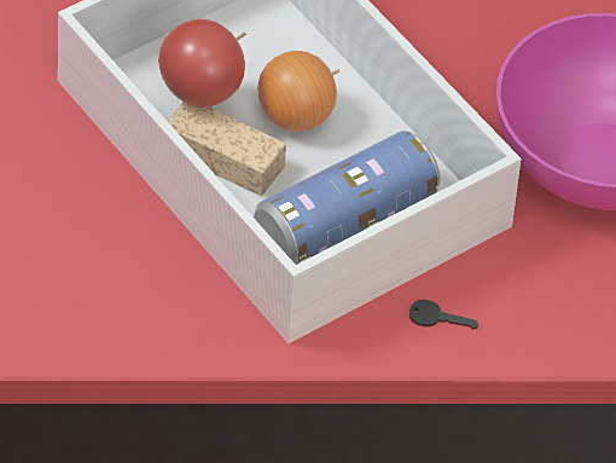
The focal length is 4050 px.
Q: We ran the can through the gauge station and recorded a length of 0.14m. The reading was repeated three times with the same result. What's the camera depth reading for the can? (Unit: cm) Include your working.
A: True size ≈ 14.0 cm (as stated)
Opposite edges: (271, 236), (432, 156)
Size in the image = √((432 − 271)² + (236 − 156)²) = 180 px
Distance = focal length × true size / size in the image = 4050 × 14.0 / 180 = 315.0 cm
